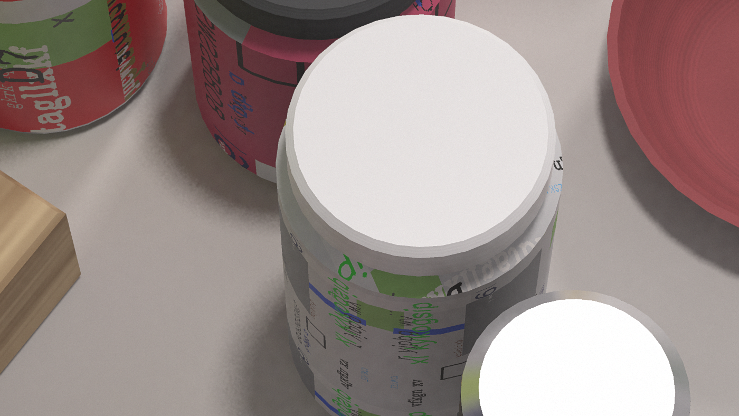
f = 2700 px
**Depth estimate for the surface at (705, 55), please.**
about 802 mm

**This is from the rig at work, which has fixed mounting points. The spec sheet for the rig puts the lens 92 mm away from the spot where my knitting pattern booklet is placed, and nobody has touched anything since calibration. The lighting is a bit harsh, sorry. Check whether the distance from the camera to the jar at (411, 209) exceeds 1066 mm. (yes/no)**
no

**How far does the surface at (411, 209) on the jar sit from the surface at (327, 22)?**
about 75 mm

